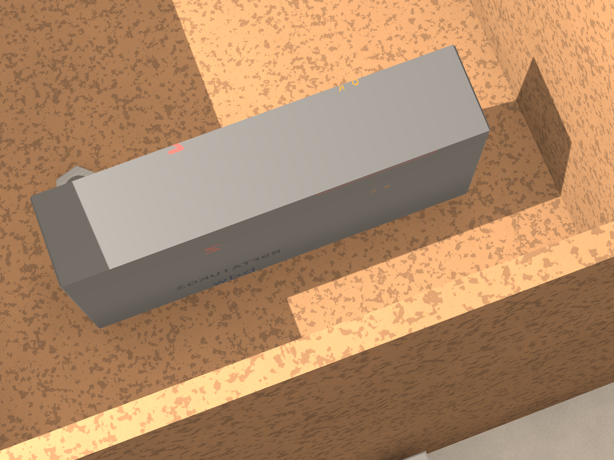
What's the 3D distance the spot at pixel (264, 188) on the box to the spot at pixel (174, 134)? About 121mm
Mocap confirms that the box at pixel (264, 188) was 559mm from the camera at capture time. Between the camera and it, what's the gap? 559mm
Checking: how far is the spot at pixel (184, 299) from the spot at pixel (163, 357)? About 29mm
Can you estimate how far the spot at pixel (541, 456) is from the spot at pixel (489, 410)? About 58mm
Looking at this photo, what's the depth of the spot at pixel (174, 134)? About 673mm
